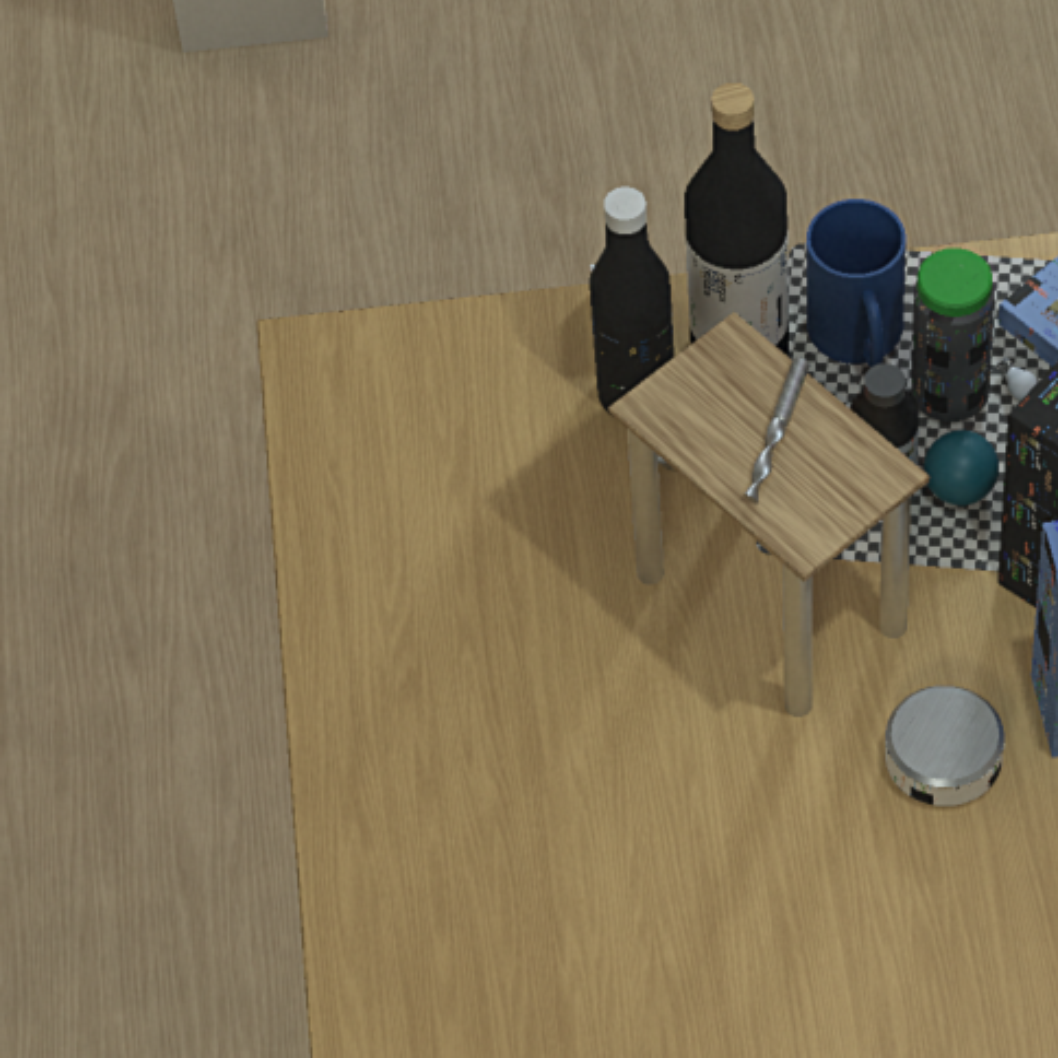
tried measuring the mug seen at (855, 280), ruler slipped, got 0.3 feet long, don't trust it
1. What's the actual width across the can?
approximately 0.3 feet
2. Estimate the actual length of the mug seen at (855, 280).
approximately 0.4 feet
